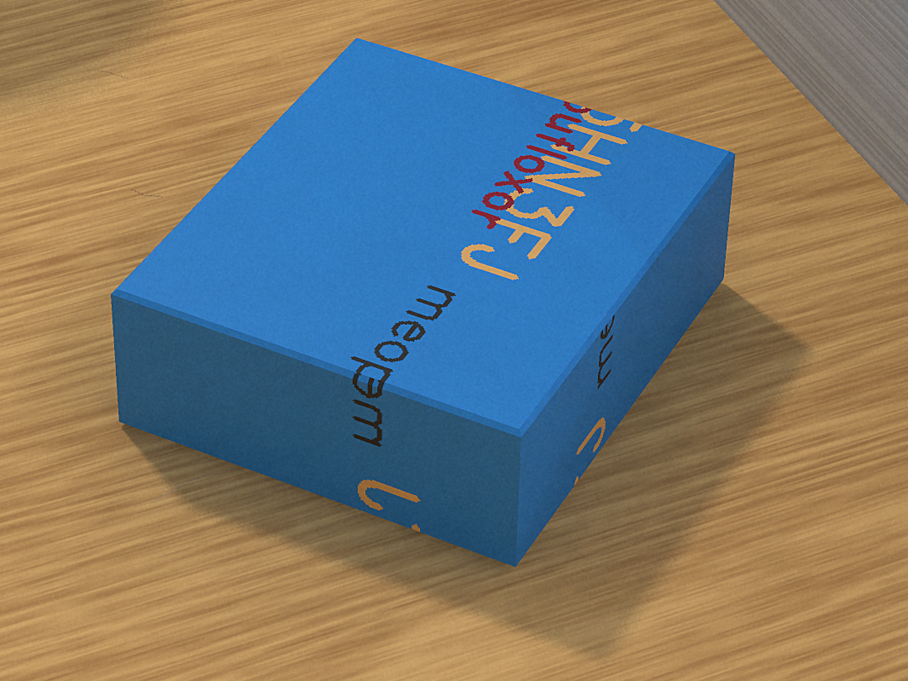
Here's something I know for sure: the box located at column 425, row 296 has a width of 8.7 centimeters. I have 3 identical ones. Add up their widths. 26.1 centimeters
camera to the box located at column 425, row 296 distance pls about 53.4 centimeters
